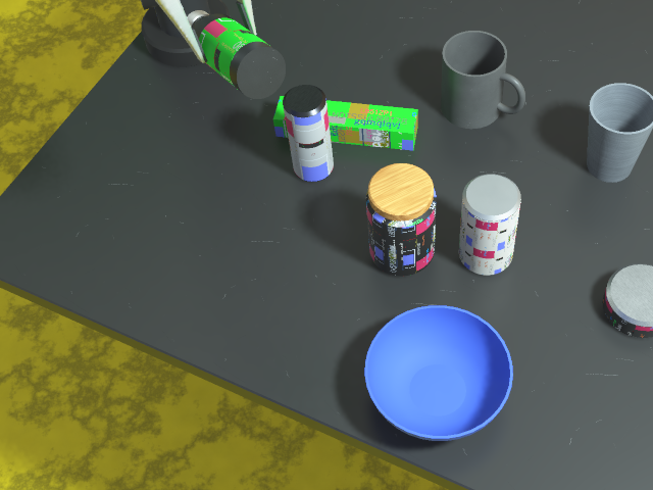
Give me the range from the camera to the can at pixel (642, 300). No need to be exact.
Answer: Around 43 inches.
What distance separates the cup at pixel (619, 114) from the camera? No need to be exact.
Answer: Close to 48 inches.
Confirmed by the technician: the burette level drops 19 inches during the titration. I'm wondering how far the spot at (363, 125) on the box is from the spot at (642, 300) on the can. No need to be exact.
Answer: 17 inches or so.
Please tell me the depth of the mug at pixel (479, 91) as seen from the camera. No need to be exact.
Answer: Maybe 49 inches.
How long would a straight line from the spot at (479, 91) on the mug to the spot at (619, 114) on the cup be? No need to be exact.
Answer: They're about 7 inches apart.
